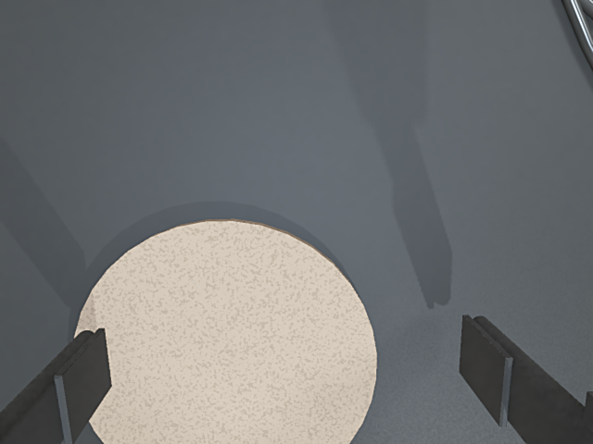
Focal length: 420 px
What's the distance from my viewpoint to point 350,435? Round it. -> Roughly 5 in
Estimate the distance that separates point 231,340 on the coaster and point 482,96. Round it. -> Roughly 4 in
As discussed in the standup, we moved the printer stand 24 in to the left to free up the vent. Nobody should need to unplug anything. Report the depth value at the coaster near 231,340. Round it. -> Roughly 5 in
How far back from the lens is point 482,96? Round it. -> Roughly 5 in
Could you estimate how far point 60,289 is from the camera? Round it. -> Roughly 5 in
